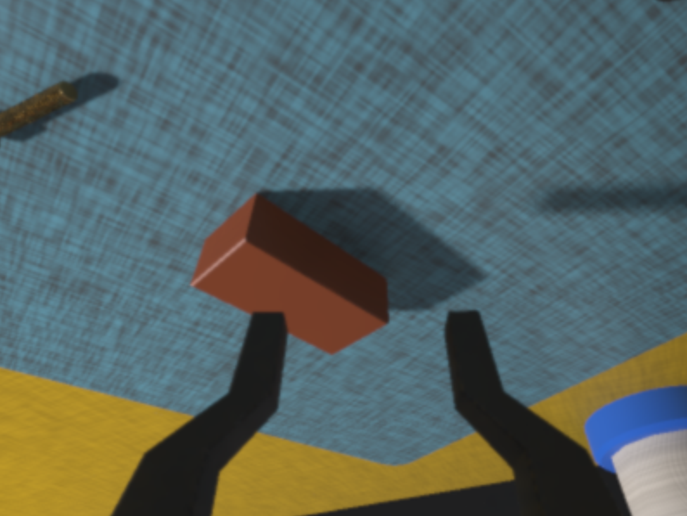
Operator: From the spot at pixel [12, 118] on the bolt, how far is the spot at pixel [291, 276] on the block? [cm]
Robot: 9 cm
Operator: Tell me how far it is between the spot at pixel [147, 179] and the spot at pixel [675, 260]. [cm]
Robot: 21 cm
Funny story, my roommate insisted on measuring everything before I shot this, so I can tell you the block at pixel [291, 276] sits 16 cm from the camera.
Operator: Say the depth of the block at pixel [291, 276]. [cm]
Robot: 16 cm
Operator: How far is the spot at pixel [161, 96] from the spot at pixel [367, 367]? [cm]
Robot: 17 cm
